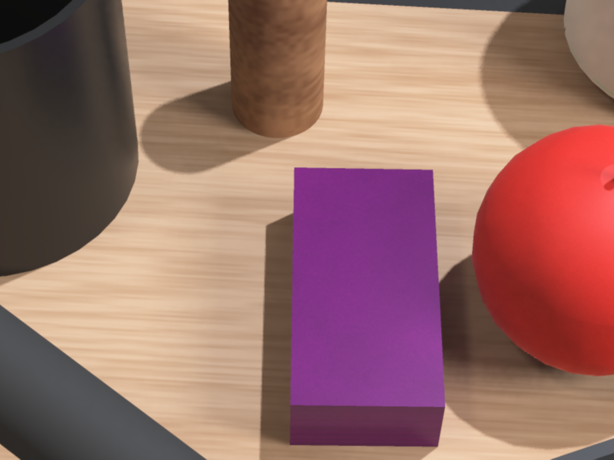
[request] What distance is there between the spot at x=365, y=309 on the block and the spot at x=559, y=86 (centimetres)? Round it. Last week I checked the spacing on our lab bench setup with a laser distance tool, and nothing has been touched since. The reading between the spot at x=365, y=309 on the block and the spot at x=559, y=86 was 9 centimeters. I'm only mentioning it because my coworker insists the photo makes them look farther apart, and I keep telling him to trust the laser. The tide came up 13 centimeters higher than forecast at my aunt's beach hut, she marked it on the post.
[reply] 9 centimeters
